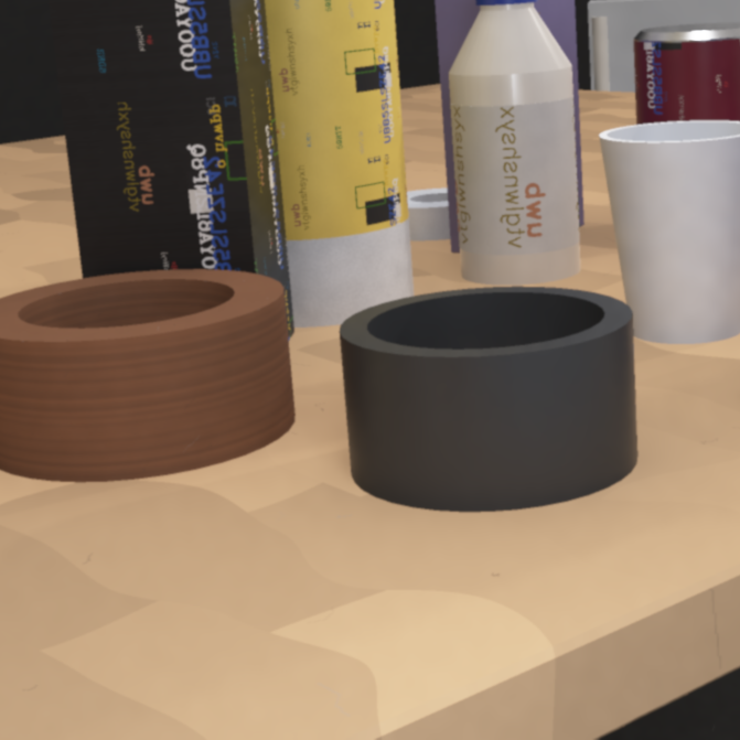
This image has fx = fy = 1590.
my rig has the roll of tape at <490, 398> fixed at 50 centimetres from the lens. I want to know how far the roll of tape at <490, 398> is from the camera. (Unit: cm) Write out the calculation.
Depth ≈ 50.0 cm (your figure)
So the depth is 50.0 cm.
